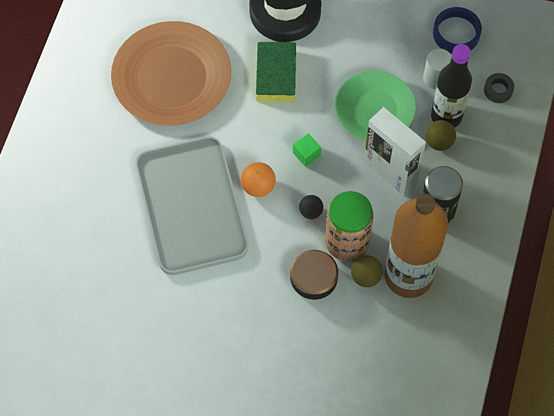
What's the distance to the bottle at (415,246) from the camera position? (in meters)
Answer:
2.19 meters
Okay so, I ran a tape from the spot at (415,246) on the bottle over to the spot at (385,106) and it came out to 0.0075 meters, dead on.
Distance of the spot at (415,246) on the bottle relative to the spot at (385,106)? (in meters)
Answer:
0.0075 meters can't be right. It looks like about 0.45 meters.
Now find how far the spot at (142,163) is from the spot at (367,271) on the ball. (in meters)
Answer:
0.48 meters
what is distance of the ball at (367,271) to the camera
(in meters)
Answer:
2.36 meters
